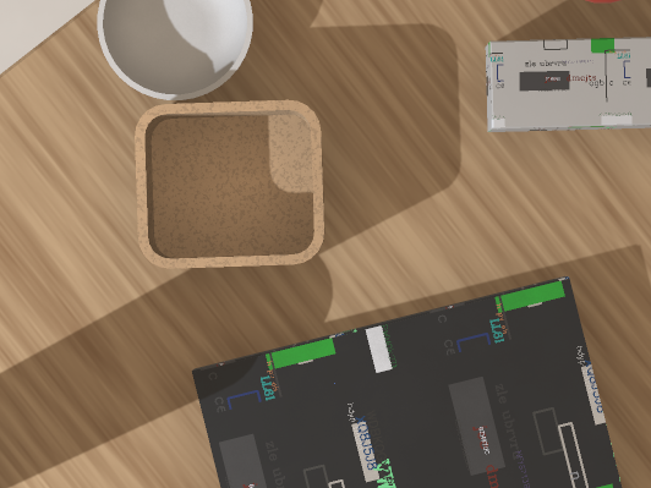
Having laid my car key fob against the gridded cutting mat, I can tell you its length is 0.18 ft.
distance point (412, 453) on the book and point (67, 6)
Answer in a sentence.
As the crow flies, point (412, 453) on the book to point (67, 6) is 3.1 ft.
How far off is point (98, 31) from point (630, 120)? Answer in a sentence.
From point (630, 120) to point (98, 31) it is 0.9 ft.
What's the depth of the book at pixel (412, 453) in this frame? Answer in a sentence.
The book at pixel (412, 453) has a depth from the camera of 4.2 ft.
